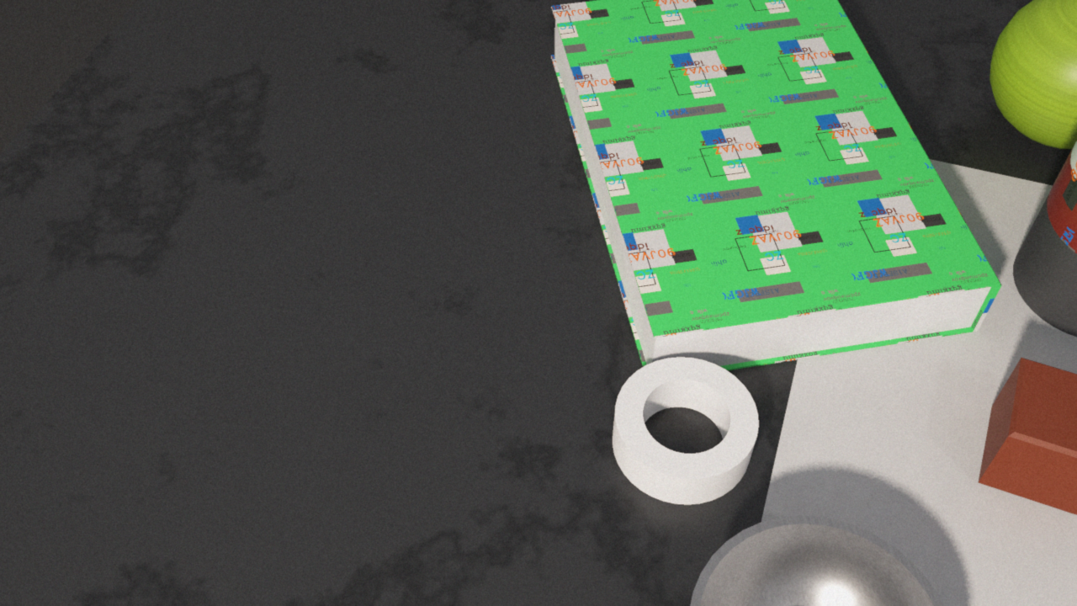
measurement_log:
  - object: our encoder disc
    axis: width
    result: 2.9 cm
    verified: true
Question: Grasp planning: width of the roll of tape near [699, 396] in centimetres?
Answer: 5.1

